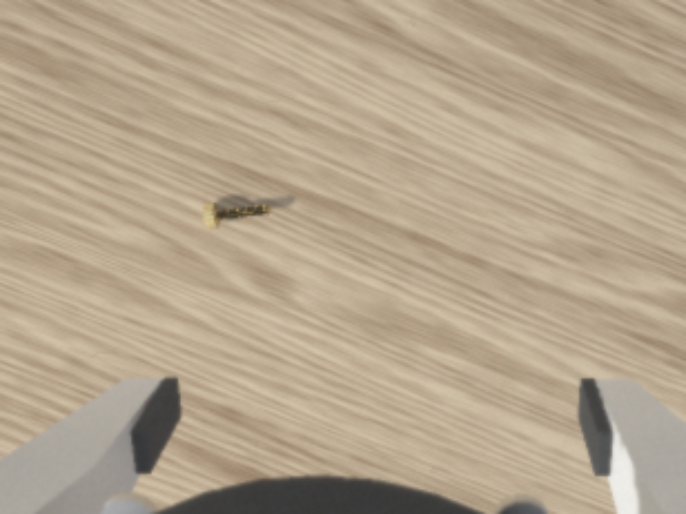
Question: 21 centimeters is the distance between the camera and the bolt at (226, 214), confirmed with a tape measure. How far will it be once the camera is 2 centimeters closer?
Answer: 19 centimeters

